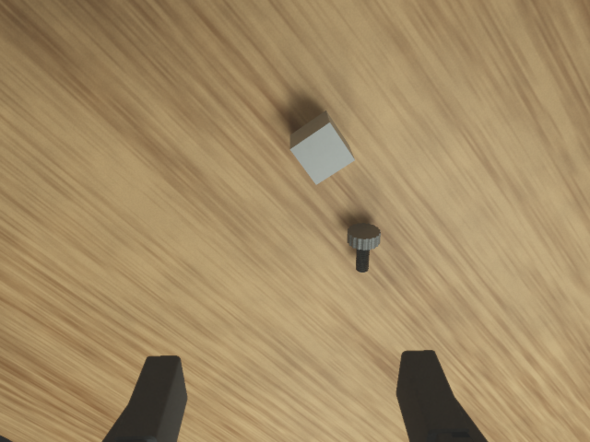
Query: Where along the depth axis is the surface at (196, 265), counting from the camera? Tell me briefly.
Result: Close to 26.3 cm.
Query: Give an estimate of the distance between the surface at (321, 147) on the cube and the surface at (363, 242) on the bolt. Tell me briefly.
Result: About 6.3 cm, straight-line.
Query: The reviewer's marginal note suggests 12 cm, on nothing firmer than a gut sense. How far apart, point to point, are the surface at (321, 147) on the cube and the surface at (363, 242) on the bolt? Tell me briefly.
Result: The distance is about 6.3 cm.
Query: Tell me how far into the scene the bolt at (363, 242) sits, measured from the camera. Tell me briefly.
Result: The depth is 23.4 cm.
